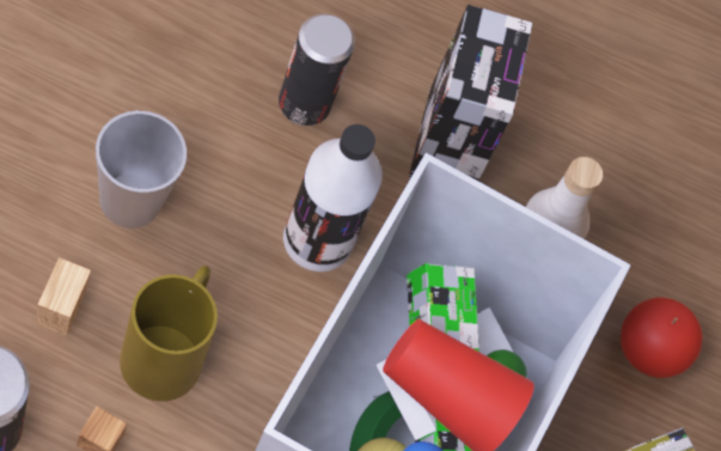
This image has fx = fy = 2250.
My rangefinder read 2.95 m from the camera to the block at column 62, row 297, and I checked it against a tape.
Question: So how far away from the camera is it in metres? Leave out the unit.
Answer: 2.95

